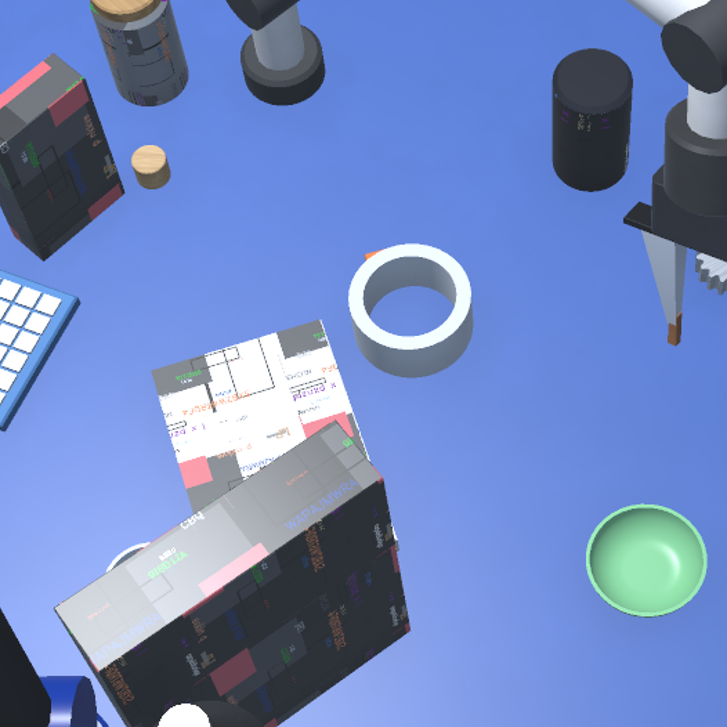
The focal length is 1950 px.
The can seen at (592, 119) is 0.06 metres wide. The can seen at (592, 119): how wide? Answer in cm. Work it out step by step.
Physical size = 6.0 cm (from the question)
So the width is 6.0 cm.
